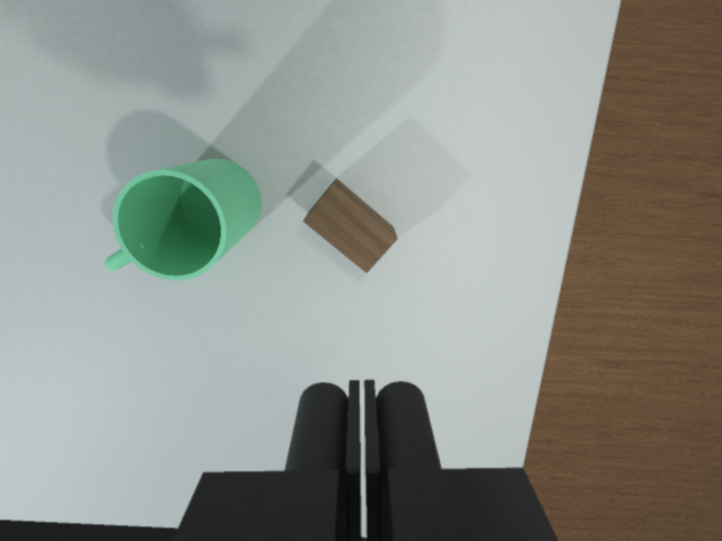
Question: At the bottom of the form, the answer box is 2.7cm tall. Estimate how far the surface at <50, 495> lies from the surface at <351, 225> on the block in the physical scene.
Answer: Roughly 40.9cm.

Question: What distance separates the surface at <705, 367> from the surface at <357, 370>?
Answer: Roughly 111.6cm.

